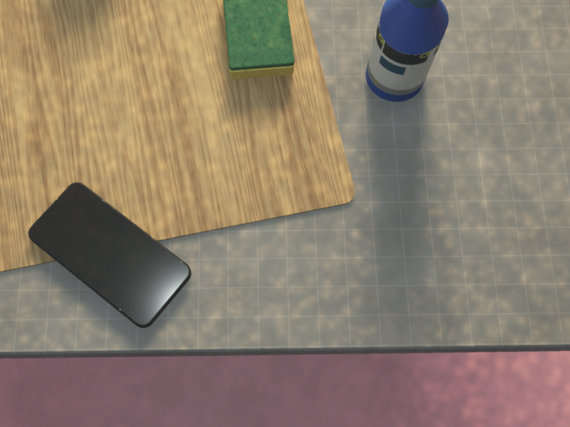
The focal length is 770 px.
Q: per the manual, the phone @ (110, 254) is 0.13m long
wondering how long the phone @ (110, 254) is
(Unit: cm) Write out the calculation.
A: Real size ~ 13.0 cm (given)
No estimate is needed, so the answer is 13.0 cm.
